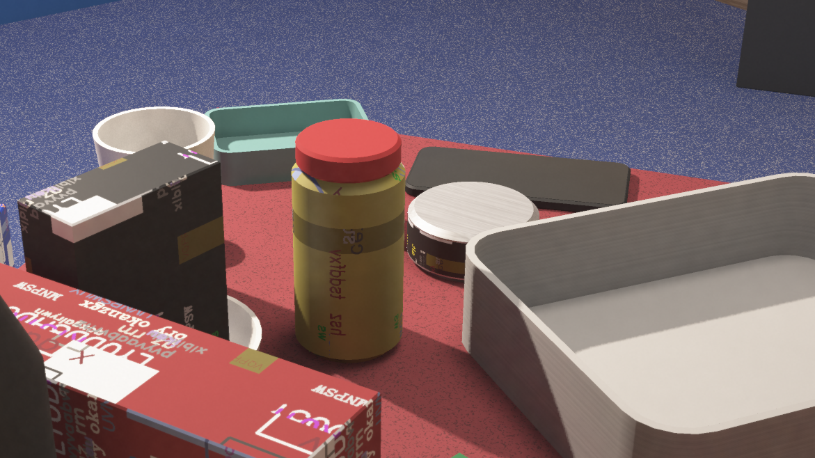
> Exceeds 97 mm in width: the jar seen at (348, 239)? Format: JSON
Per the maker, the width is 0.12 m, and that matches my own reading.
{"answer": true}
